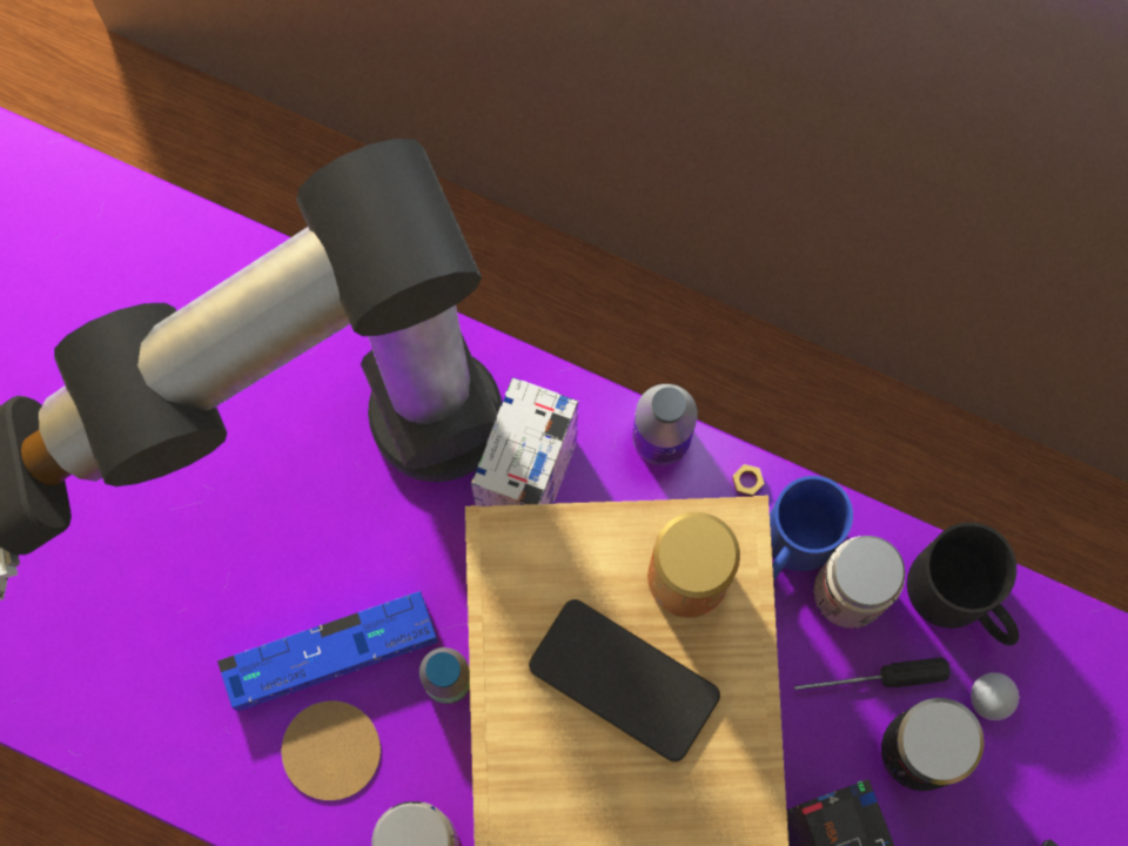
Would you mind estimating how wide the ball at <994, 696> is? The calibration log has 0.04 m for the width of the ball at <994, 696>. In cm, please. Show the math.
Real size = 4.0 cm, as given
No estimate is needed, so the answer is 4.0 cm.
